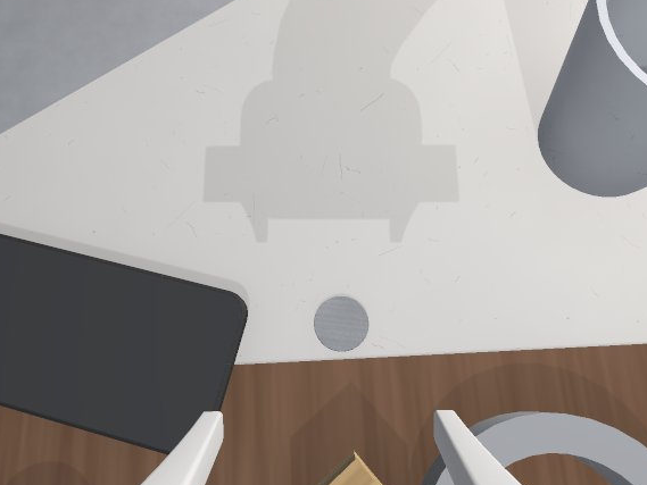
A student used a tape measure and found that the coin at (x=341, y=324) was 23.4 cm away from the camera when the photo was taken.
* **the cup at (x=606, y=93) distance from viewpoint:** 18.2 cm
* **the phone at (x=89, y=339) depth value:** 22.9 cm
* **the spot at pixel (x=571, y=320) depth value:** 23.3 cm
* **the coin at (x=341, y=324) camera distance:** 23.4 cm
